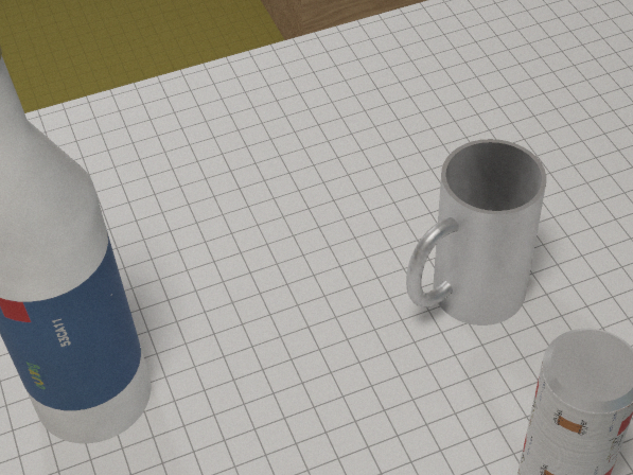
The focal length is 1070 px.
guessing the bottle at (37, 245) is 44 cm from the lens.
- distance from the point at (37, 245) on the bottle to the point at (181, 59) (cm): 155.7
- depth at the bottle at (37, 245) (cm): 54.5
